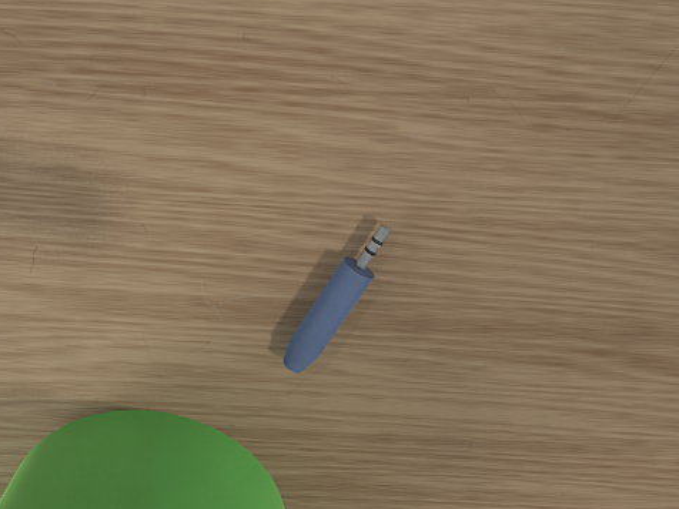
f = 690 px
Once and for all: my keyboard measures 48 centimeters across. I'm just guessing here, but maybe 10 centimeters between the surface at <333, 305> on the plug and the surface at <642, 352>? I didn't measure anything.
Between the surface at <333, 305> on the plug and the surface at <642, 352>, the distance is 9 centimeters.
